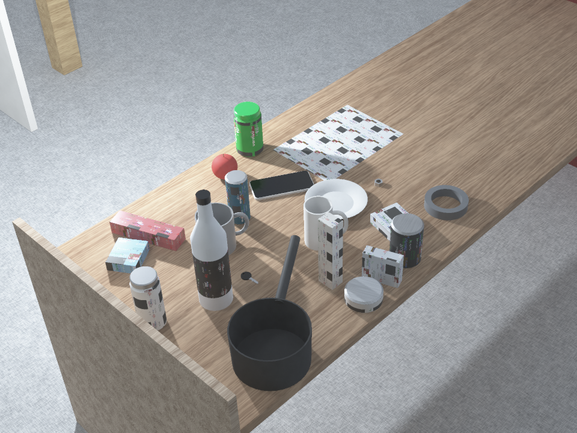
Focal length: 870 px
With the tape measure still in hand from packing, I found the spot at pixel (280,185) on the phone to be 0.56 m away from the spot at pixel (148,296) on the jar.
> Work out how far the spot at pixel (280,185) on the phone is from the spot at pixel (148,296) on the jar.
I'll go with the given 0.56 m.
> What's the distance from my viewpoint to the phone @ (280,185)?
2.2 m.
